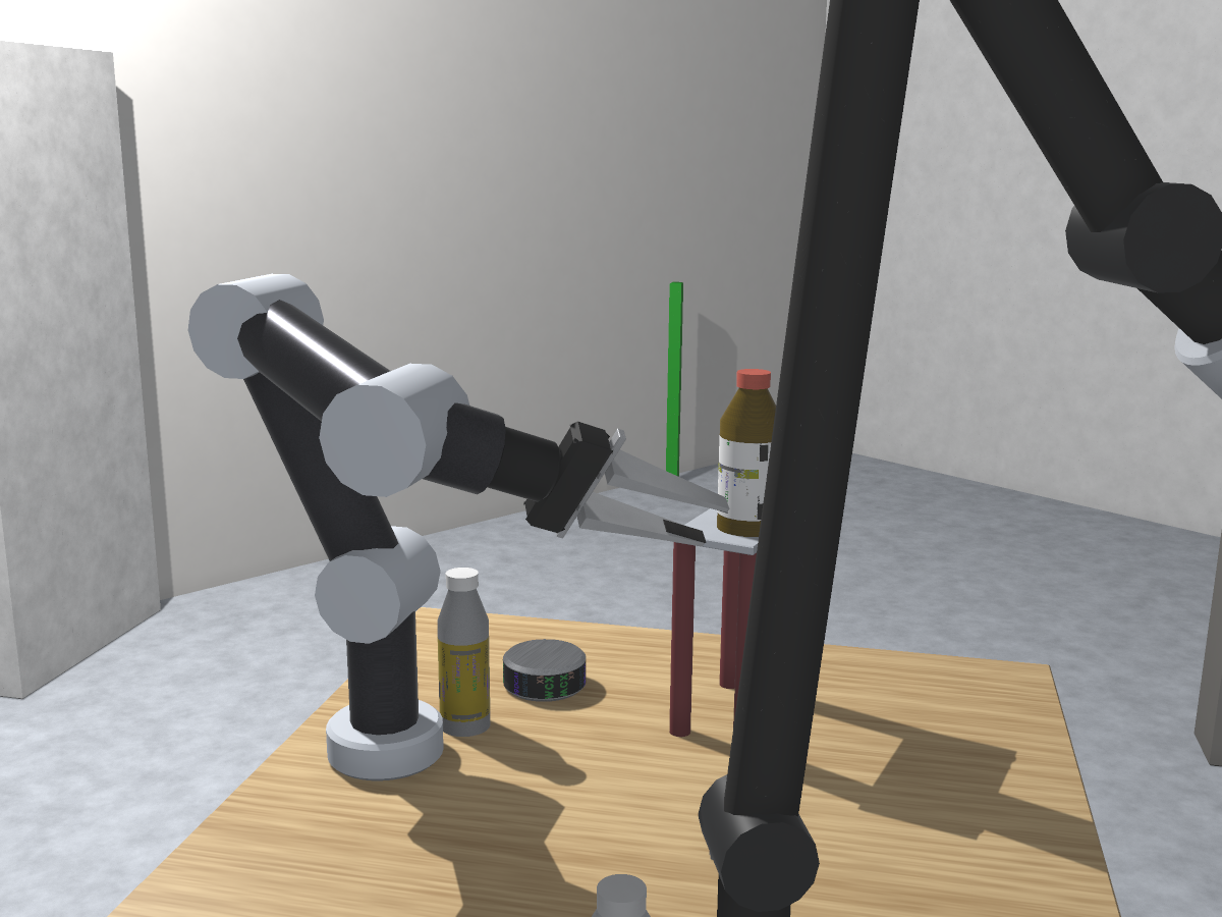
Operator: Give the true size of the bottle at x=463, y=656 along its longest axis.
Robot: 6.3 inches
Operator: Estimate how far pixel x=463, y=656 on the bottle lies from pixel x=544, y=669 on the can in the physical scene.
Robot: 4.5 inches
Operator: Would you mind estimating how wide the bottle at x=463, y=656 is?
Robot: 1.9 inches
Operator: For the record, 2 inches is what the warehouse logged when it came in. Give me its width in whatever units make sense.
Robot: 2 inches
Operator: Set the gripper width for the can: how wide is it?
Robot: 3.5 inches
